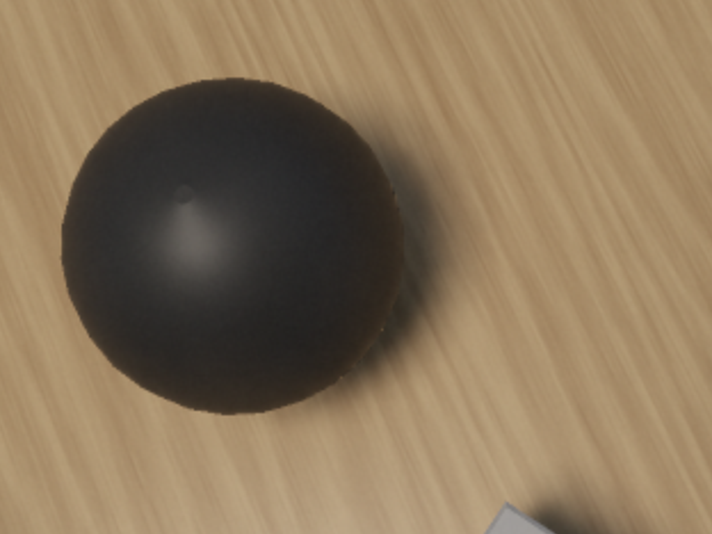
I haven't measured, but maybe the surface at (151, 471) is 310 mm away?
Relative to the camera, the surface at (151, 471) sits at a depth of 278 mm.
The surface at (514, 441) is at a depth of 265 mm.
